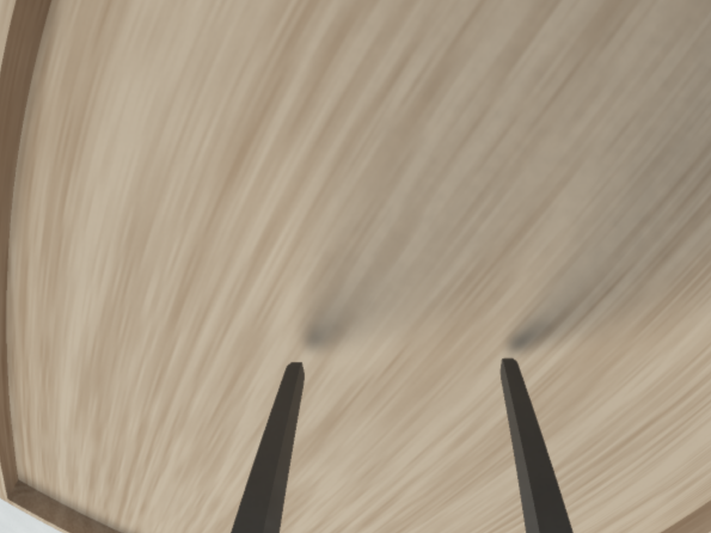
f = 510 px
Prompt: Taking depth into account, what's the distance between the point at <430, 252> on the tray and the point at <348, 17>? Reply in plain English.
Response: About 4.2 cm apart.

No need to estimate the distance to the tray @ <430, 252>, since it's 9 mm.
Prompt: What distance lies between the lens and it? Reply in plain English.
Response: Roughly 9 cm. The 9 mm figure must have the wrong number or unit.

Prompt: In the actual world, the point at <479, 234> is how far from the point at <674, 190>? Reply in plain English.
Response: 3.6 cm or so.

